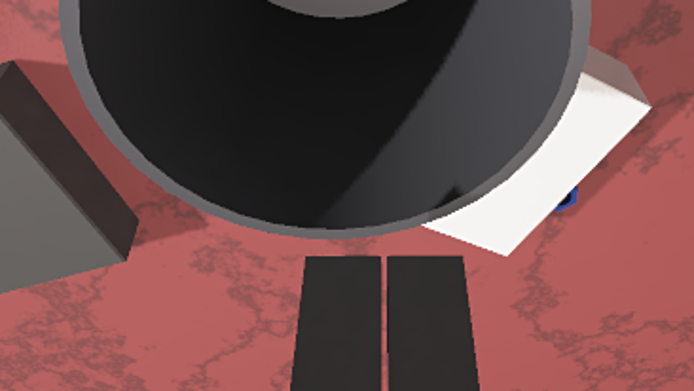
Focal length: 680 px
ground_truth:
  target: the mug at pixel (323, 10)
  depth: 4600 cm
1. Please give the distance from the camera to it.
That 4600 cm doesn't fit this picture. I'd estimate 20.3 cm.
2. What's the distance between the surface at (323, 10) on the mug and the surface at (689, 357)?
Straight line: 27.1 cm.
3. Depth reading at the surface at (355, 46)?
Its depth is about 19.2 cm.
